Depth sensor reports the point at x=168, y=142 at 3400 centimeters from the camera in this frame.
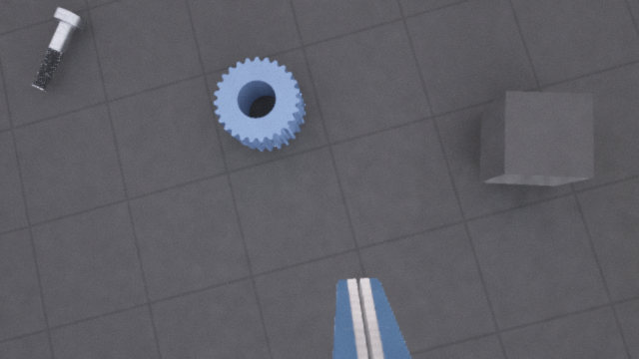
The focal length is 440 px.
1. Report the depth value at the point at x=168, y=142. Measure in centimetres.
It looks closer to 18 centimeters, so I'd double-check that 3400 centimeters.
